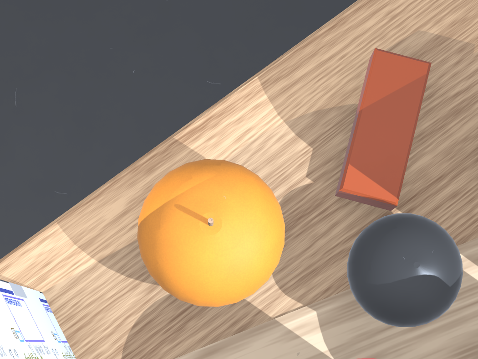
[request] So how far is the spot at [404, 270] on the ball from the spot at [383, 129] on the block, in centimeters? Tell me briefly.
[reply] roughly 8.6 cm
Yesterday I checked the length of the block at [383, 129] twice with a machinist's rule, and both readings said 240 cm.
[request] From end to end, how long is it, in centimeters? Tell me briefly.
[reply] About 8.2 cm, going by the photo. Is 240 cm a typo?
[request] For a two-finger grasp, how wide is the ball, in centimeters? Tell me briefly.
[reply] Probably around 5.5 cm.
